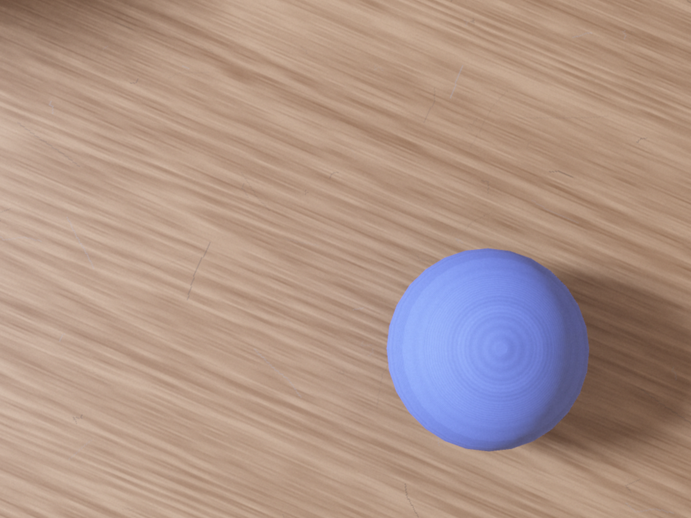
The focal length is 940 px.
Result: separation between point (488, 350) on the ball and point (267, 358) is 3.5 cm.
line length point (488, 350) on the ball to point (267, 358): 3.5 cm.
